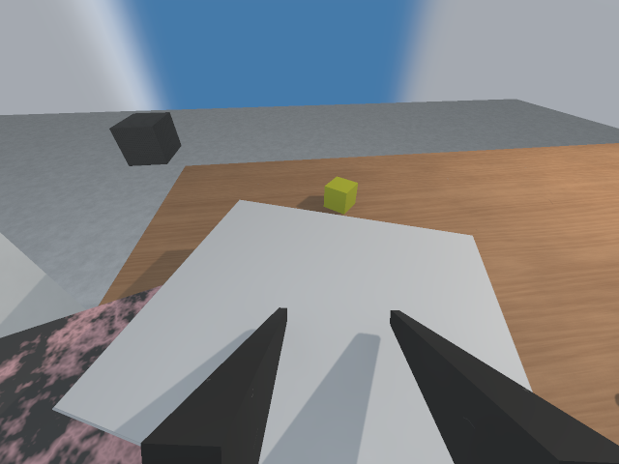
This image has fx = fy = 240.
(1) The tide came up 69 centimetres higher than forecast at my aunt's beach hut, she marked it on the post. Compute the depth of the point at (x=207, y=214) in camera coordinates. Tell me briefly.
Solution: Around 27 centimetres.
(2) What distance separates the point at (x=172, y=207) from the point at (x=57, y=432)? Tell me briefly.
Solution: That's roughly 20.9 centimetres.
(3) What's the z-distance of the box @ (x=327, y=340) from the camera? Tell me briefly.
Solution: 10.8 centimetres, roughly.
